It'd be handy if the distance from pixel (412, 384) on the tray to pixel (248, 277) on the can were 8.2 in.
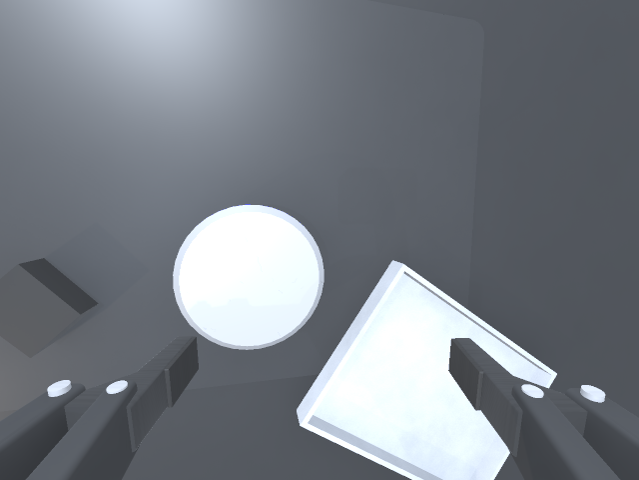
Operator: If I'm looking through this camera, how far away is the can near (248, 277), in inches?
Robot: 6.5 in
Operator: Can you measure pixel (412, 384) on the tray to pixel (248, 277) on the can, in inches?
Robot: 6.4 in
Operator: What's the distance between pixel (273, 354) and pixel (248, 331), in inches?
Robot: 2 in
